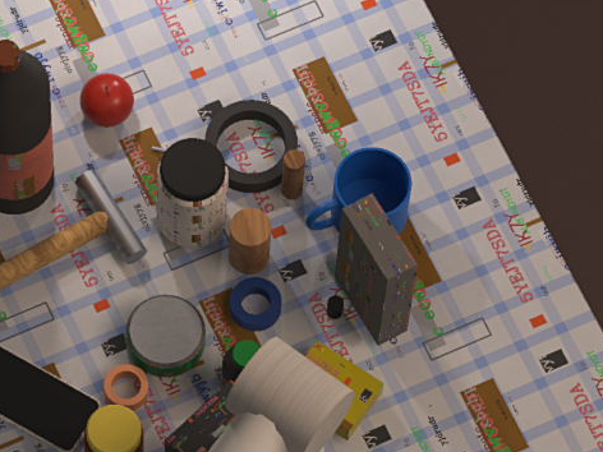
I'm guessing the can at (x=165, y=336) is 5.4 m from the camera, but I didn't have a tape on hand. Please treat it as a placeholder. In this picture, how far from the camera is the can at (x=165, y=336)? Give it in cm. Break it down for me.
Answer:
Physical size ≈ 8.3 cm
Opposite edges: (127, 336), (205, 336)
Size in the image = 205 - 127 = 78 px
Focal length ≈ 3940 px
Depth = focal length · physical size / size in the image = 3940 · 8.3 / 78 = 419.3 cm
